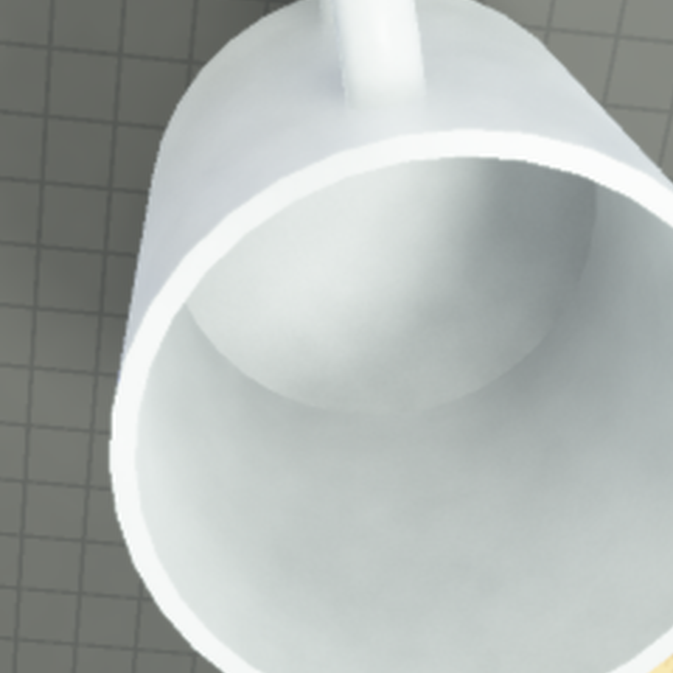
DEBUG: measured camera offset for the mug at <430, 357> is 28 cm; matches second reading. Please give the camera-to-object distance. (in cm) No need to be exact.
28 cm
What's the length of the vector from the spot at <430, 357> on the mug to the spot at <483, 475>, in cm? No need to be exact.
3 cm
